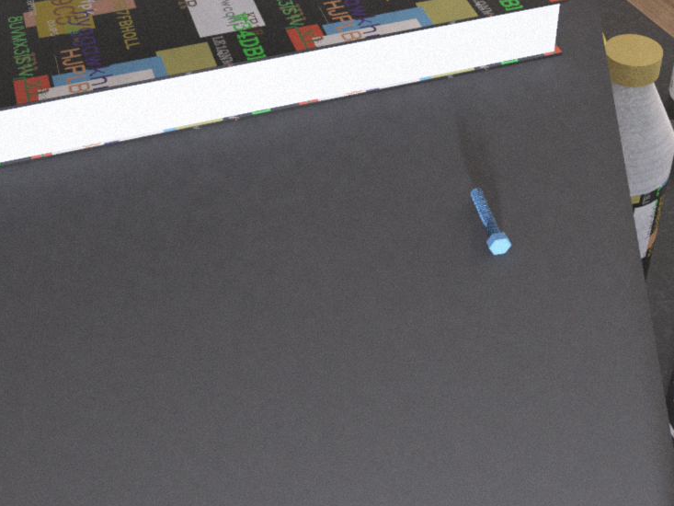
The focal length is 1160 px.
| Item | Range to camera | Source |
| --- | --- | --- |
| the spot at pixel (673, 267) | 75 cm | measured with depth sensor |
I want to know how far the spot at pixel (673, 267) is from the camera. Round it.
75 cm
